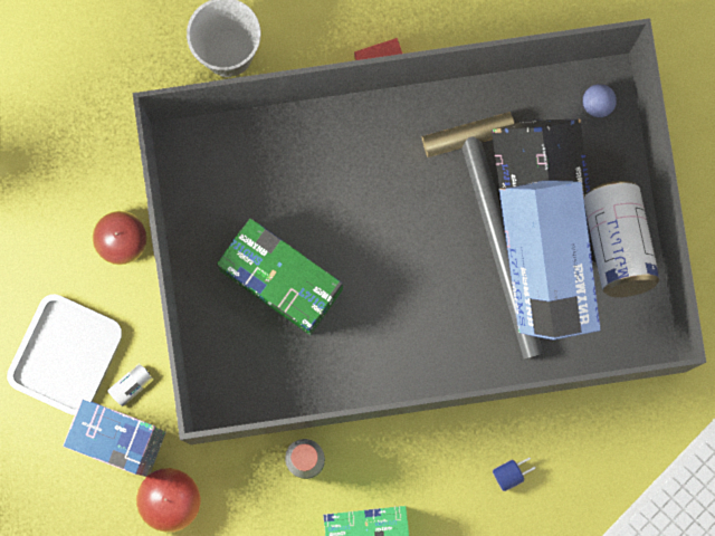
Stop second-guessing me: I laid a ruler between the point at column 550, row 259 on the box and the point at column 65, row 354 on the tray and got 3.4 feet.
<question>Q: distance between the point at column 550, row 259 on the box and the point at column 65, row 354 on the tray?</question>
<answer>3.4 feet.</answer>
